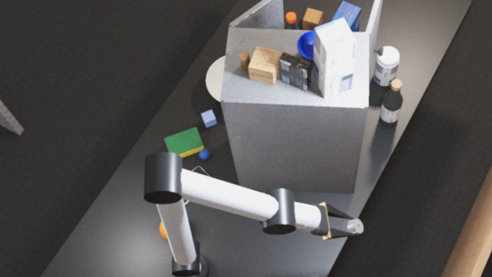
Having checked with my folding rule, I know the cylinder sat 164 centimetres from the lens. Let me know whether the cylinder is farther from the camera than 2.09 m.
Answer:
No
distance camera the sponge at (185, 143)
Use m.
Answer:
2.17
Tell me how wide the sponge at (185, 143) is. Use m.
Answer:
0.1
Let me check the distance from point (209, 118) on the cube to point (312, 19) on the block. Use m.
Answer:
0.49
